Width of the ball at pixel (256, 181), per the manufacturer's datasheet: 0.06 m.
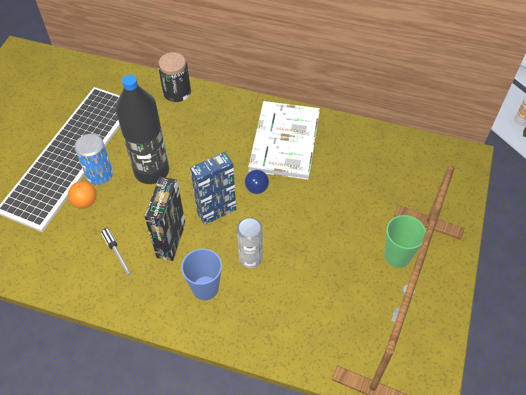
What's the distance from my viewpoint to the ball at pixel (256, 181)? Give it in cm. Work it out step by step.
Actual size ≈ 6.0 cm (your figure)
Opposite edges: (245, 181), (268, 181)
Apparent size = 268 - 245 = 23 px
Focal length ≈ 630 px
Distance = focal length * actual size / apparent size = 630 * 6.0 / 23 = 164.3 cm
